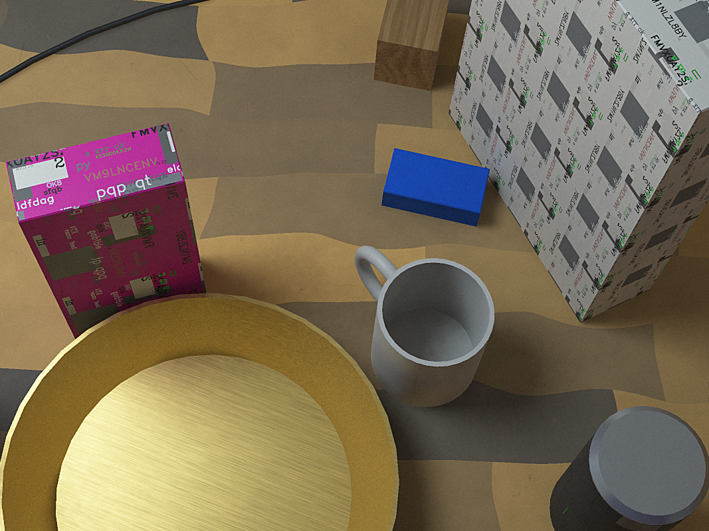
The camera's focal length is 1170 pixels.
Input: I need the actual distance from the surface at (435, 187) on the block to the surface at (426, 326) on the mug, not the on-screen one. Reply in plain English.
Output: The segment joining the surface at (435, 187) on the block and the surface at (426, 326) on the mug has a length of 0.099 m.
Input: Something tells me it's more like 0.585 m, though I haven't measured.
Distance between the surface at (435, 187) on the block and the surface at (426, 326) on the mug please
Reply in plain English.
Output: The surface at (435, 187) on the block and the surface at (426, 326) on the mug are 0.099 m apart.
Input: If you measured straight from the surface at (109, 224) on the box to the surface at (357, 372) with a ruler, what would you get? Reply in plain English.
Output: The segment joining the surface at (109, 224) on the box and the surface at (357, 372) has a length of 0.184 m.
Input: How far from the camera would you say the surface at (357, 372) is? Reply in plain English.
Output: The depth of the surface at (357, 372) is 0.732 m.
